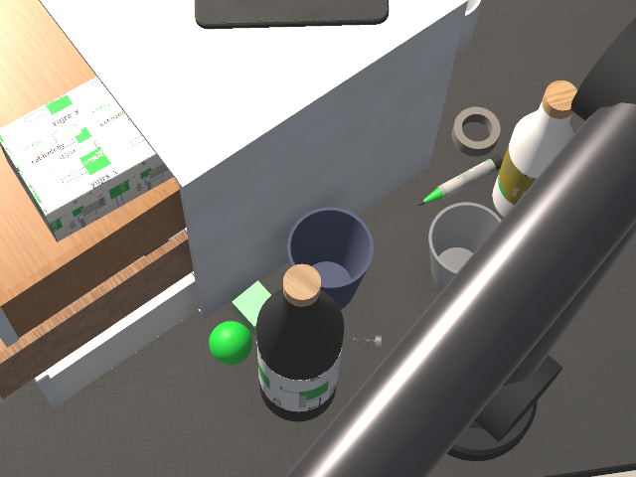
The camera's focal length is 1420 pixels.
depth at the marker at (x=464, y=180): 146.9 cm.
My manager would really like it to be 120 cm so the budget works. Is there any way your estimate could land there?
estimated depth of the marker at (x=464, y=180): 146.9 cm.
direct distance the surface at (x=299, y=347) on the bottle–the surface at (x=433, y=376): 32.8 cm.
